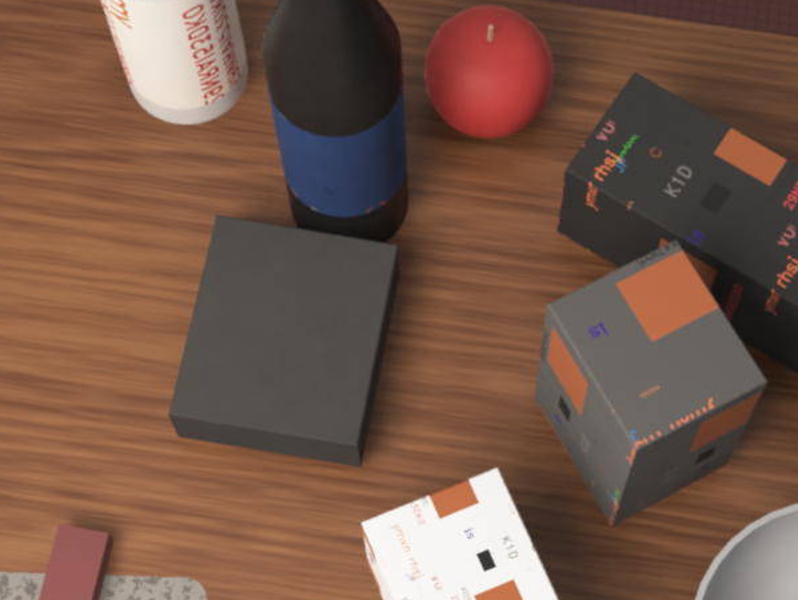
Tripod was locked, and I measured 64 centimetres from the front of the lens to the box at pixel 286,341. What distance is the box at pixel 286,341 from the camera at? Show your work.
Distance ≈ 64.0 cm (your figure)
Answer: 64.0 cm
